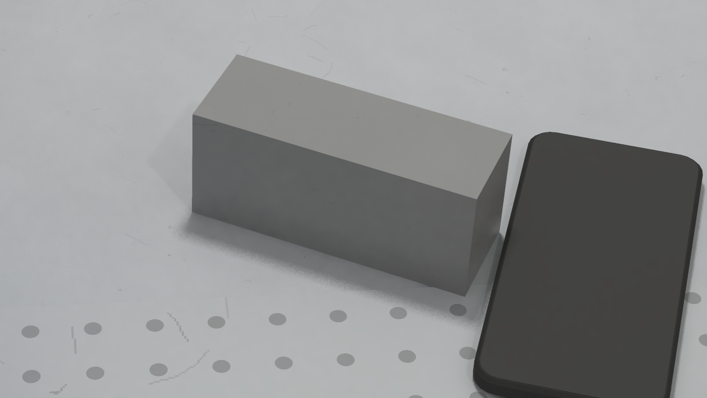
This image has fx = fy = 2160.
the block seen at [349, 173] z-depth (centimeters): 78.9
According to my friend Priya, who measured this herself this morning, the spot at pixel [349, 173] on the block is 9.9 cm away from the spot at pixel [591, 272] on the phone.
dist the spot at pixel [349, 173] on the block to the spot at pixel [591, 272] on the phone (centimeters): 9.9
